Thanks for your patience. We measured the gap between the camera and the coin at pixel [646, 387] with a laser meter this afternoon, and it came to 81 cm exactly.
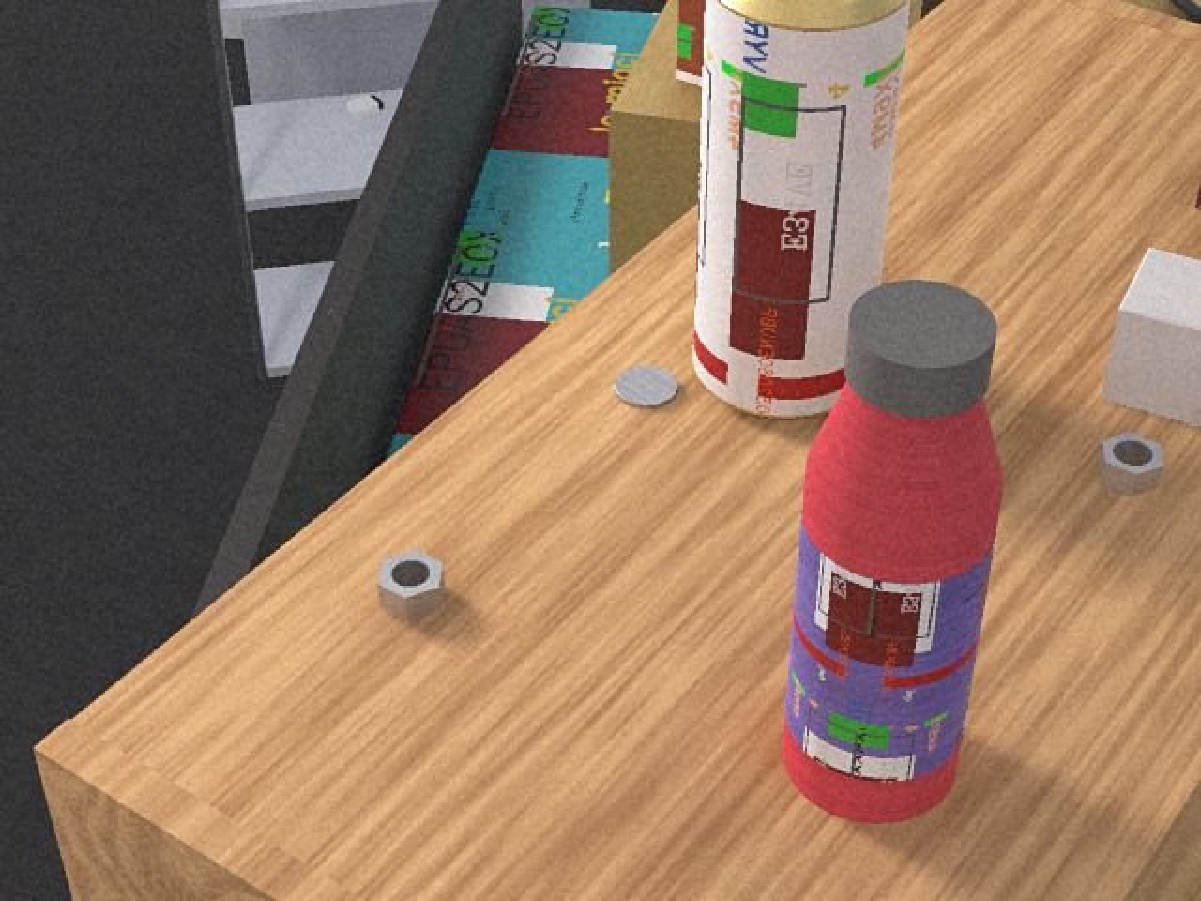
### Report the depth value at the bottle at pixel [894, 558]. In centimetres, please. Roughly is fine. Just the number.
58

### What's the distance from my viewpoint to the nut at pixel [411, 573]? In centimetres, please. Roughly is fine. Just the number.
73

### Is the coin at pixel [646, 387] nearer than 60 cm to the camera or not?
No

